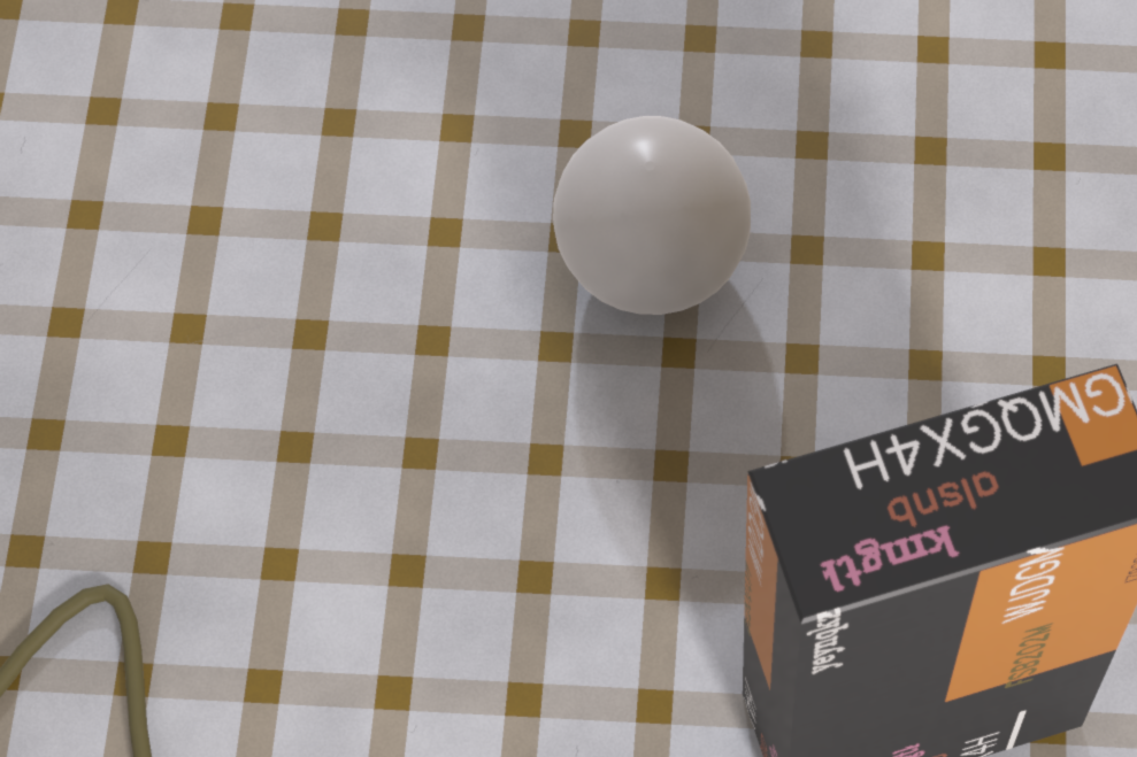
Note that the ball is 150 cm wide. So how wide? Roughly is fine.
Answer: It looks closer to 6 cm, so I'd double-check that 150 cm.
